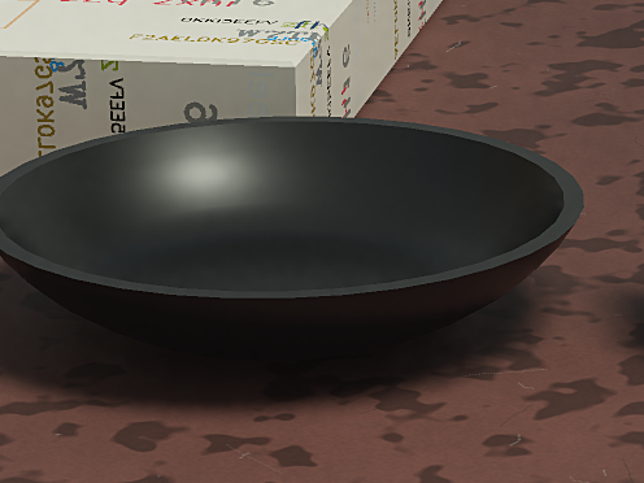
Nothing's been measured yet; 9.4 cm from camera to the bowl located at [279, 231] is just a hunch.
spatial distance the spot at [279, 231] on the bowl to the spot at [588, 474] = 10.5 cm.
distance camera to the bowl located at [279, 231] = 54.8 cm.
